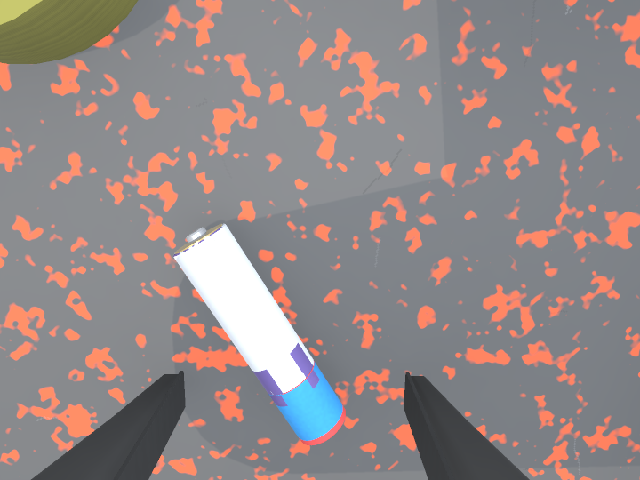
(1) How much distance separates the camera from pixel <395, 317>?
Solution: 3.4 inches
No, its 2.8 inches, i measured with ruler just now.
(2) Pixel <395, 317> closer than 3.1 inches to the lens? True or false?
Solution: true
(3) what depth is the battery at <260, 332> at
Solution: 2.4 inches
